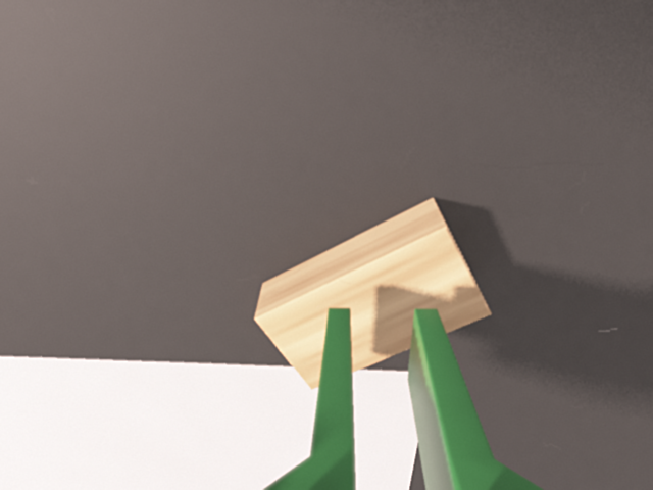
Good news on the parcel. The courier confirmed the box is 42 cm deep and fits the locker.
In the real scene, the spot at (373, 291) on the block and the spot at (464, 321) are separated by 2.6 cm, point to point.
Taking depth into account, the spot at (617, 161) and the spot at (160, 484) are 19.3 cm apart.
